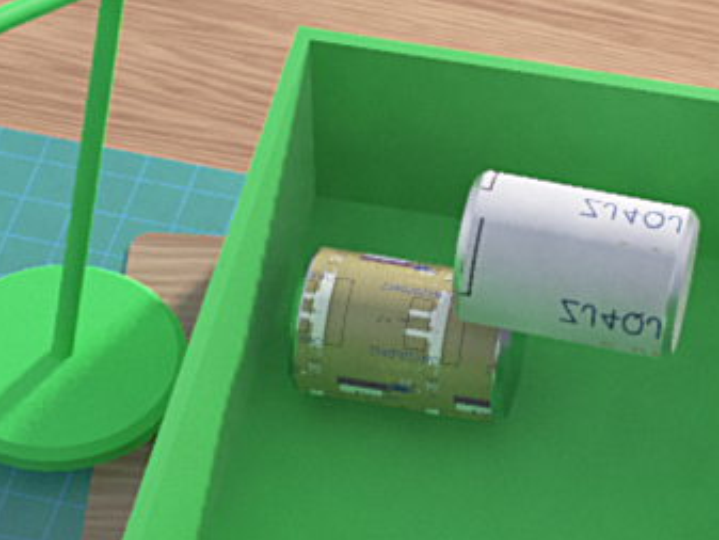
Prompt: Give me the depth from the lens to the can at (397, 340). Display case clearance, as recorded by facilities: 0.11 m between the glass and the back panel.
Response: 2.3 m from the camera.

